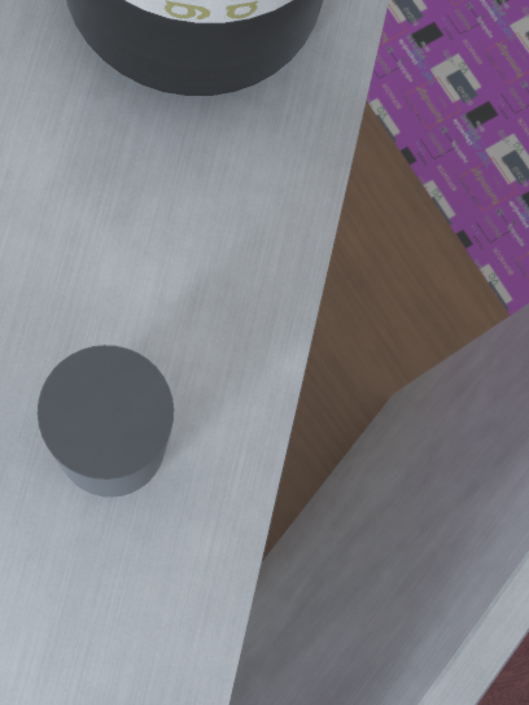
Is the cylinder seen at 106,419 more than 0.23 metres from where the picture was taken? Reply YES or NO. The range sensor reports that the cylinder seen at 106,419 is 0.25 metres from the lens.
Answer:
YES
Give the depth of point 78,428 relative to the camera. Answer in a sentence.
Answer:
It's 0.248 metres away.
